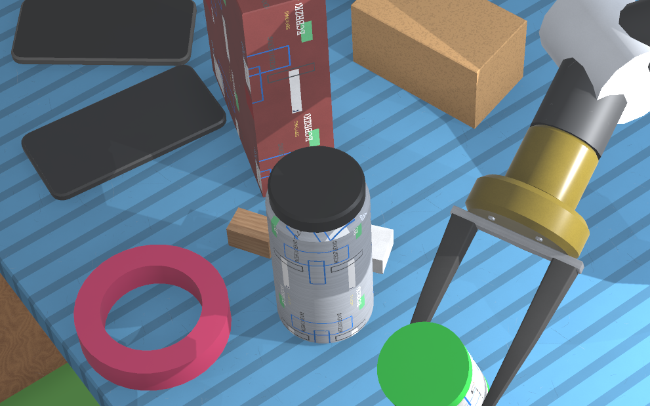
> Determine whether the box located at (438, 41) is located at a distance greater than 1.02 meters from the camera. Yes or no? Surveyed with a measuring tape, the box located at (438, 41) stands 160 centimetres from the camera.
Yes
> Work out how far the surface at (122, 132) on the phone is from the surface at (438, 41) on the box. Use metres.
0.31
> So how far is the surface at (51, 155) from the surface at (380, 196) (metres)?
0.32
